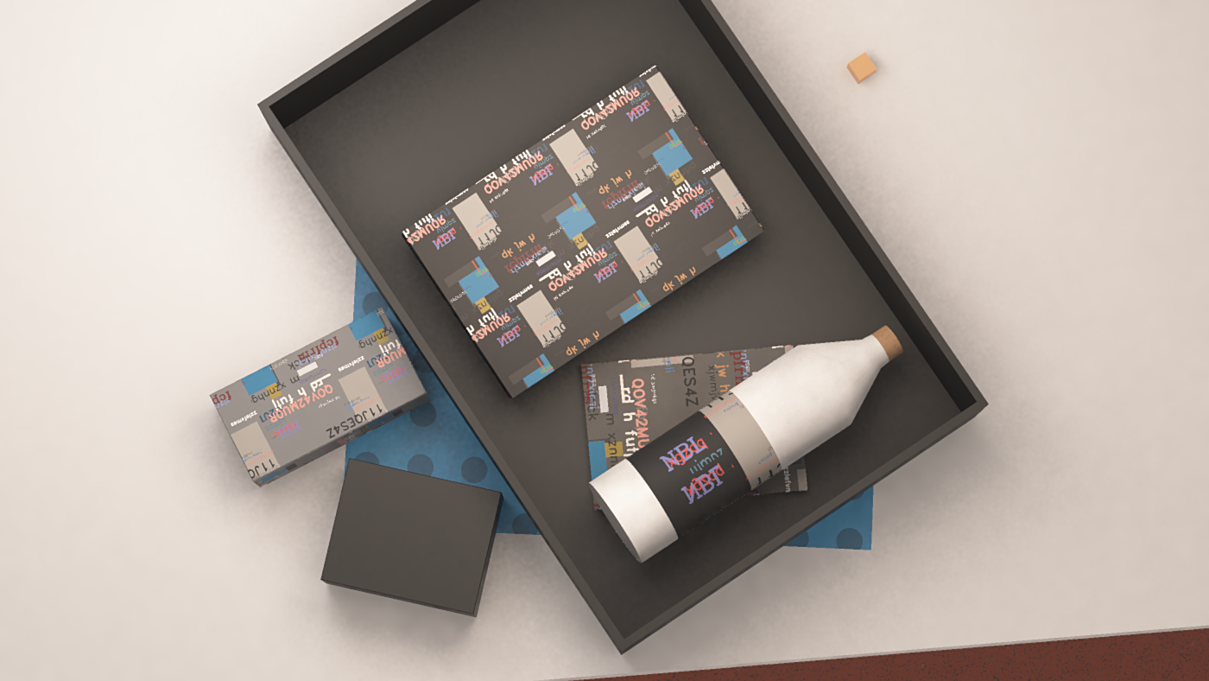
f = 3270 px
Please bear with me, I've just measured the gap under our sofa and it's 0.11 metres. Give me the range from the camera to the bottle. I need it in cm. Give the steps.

Actual size ≈ 31.8 cm
Edge pixels: (611, 525), (895, 337)
Size in the image = √((895 − 611)² + (525 − 337)²) = 341 px
Depth = focal length × actual size / size in the image = 3270 × 31.8 / 341 = 304.9 cm
